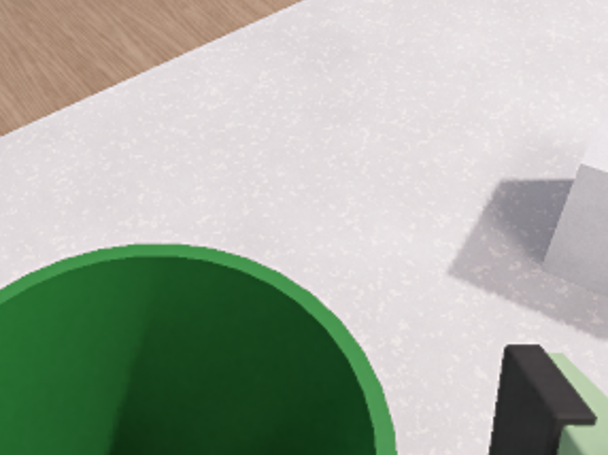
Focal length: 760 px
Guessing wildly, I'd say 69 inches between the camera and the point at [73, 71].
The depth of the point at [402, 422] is 8.4 inches.
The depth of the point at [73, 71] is 62.2 inches.
